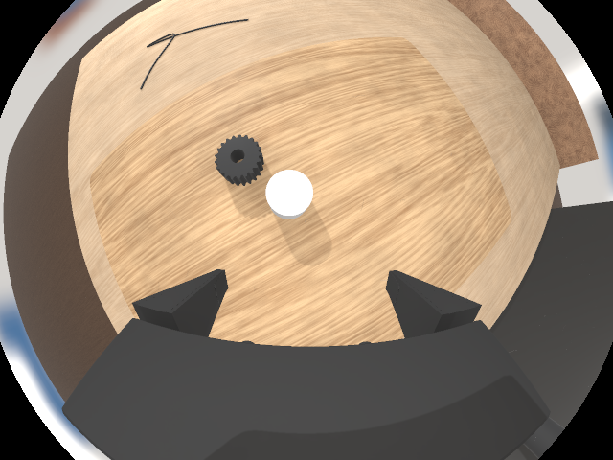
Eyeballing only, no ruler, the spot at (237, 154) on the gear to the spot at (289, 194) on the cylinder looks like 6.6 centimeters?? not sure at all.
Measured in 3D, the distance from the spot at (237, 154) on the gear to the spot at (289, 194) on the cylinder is 6.3 centimeters.
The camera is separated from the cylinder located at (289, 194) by 14.8 centimeters.
